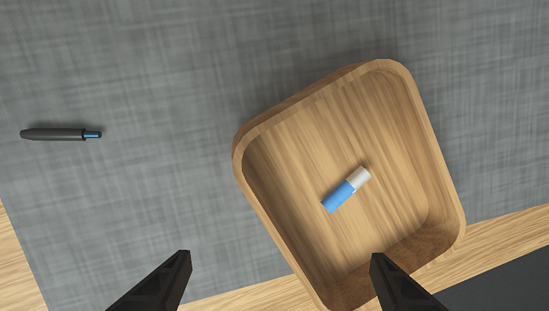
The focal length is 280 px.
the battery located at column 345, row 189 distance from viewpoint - 25.1 cm.
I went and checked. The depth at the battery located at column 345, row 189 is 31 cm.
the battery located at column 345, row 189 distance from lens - 31 cm.
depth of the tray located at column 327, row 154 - 31.5 cm.
